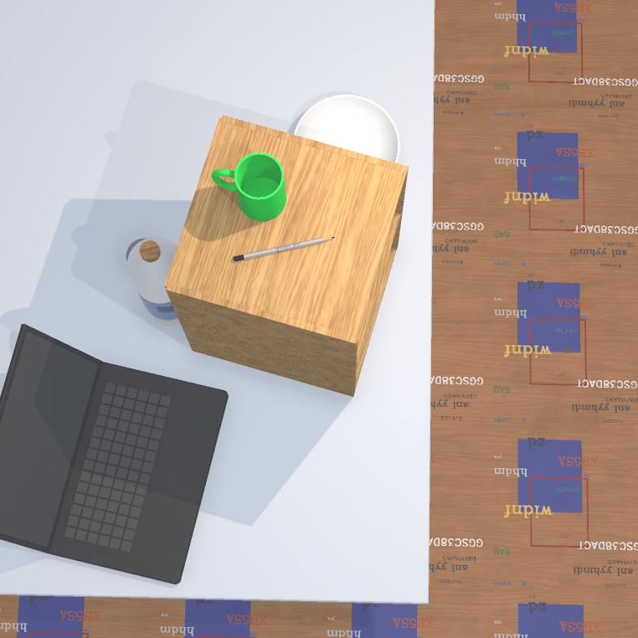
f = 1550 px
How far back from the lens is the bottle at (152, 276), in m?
About 2.37 m.
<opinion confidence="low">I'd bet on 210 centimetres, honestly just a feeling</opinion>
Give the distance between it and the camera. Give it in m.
About 2.37 m.
